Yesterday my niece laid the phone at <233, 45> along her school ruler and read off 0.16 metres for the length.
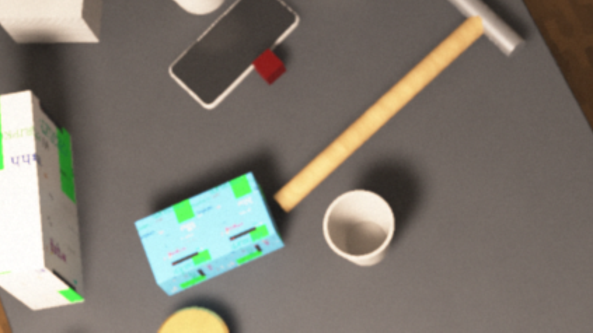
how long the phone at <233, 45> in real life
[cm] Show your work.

Real span ≈ 16.0 cm (from the question)
Answer: 16.0 cm
